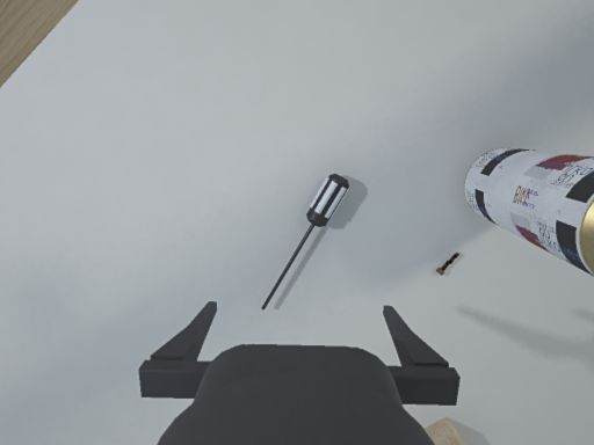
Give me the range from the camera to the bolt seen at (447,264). Roughly 11.5in.
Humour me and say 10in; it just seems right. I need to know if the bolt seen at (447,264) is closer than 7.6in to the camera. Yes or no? No
